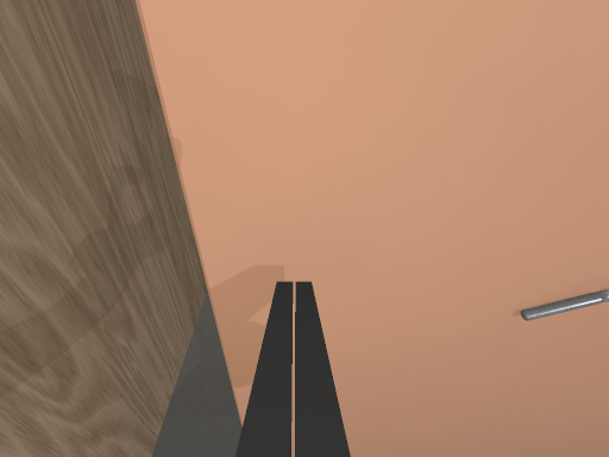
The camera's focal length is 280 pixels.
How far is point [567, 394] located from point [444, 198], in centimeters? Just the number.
23.7
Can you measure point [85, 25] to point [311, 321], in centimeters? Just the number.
62.7
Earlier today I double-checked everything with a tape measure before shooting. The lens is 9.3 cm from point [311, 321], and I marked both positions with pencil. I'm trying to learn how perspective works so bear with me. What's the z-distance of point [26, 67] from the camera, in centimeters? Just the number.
35.3
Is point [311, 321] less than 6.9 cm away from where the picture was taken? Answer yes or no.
No.
